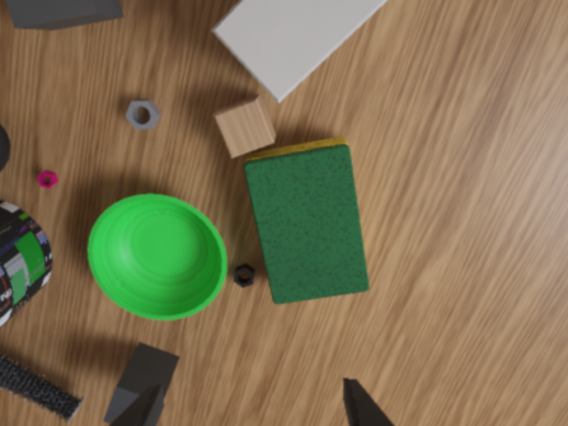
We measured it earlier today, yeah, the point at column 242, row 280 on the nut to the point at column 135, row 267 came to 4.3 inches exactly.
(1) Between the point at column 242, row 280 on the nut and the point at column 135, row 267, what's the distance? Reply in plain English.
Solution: Using the given value, 4.3 inches.
